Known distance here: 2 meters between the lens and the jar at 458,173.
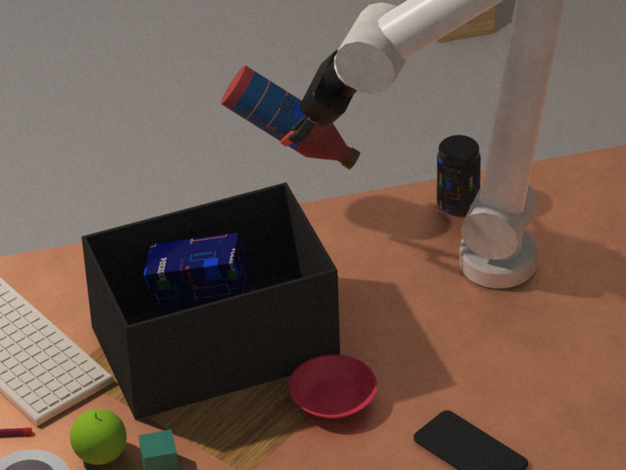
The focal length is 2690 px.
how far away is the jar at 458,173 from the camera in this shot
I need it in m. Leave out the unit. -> 2
